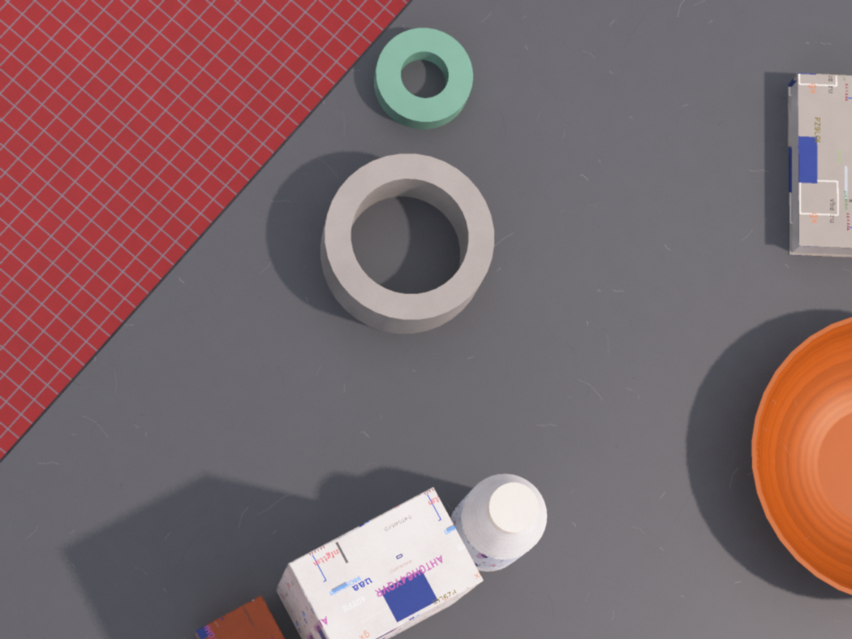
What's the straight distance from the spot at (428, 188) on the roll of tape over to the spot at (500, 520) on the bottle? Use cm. 25 cm
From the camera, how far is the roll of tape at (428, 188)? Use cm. 167 cm
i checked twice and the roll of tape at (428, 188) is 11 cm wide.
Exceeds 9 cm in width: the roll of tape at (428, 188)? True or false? true
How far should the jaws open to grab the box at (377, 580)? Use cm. 7 cm
